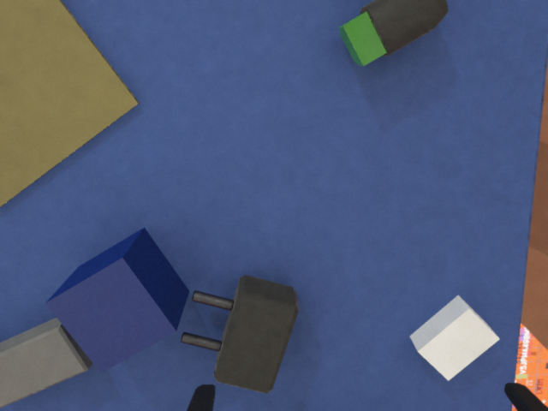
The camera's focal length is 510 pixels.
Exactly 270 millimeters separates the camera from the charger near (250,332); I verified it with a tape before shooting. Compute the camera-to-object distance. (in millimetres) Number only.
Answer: 270
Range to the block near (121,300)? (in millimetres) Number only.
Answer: 246
